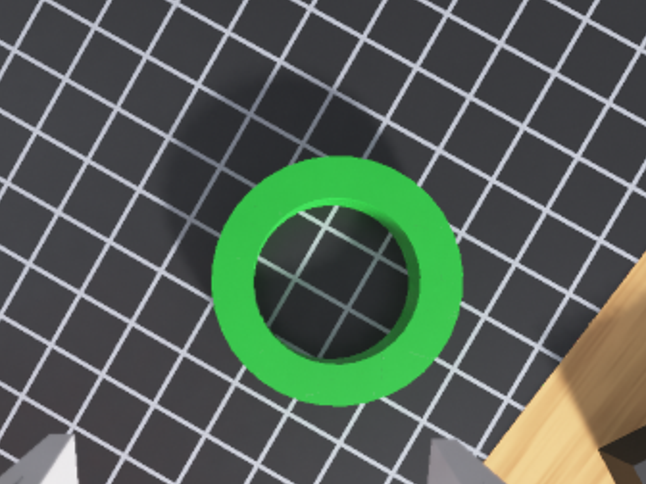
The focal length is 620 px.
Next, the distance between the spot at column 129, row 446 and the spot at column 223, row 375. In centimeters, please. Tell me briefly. roughly 5.9 cm
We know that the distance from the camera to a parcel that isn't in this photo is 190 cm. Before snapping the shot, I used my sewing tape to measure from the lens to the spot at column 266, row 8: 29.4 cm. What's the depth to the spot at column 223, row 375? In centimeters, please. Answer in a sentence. The camera is 27.8 cm from the spot at column 223, row 375.
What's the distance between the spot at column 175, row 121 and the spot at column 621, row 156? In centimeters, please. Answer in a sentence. It comes to 20.3 cm.
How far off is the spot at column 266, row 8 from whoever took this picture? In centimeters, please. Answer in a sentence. The camera is 29.4 cm from the spot at column 266, row 8.
